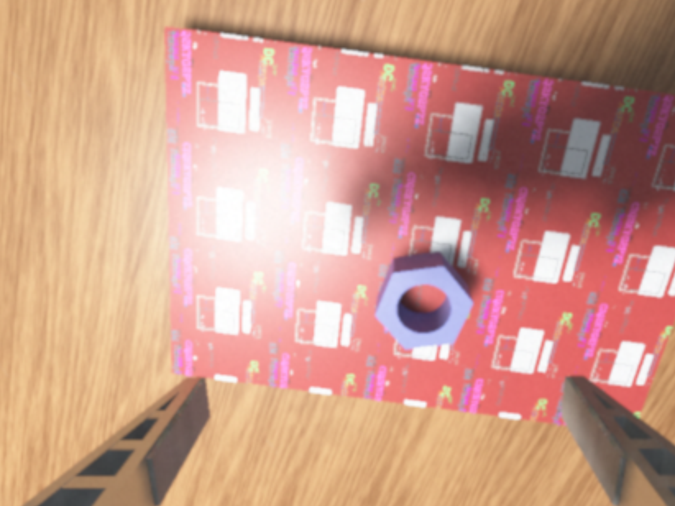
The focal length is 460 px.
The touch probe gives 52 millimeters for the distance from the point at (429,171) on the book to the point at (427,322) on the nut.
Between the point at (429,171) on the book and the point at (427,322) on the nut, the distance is 52 millimeters.
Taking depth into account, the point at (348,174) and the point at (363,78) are 31 millimeters apart.
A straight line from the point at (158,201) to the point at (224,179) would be 34 millimeters long.
